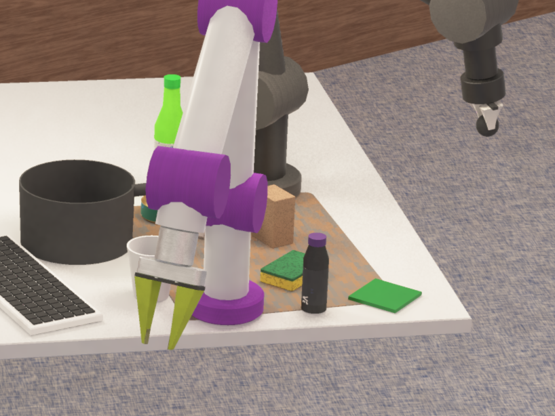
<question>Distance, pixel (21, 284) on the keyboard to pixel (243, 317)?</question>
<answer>1.2 feet.</answer>
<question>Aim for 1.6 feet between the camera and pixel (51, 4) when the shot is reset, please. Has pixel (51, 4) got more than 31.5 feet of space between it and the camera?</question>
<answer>No.</answer>
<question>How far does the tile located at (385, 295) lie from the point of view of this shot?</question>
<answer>14.7 feet.</answer>
